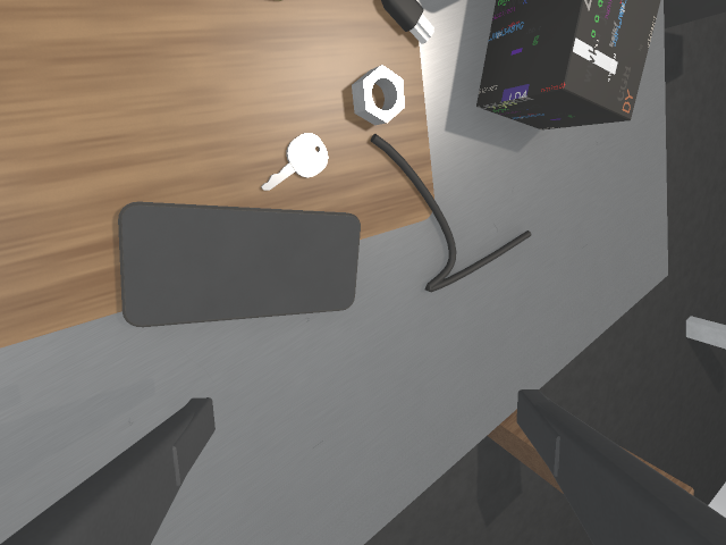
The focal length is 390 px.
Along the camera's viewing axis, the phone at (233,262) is 9.9 inches out.
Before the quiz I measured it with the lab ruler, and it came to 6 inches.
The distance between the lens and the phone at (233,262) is 6 inches.
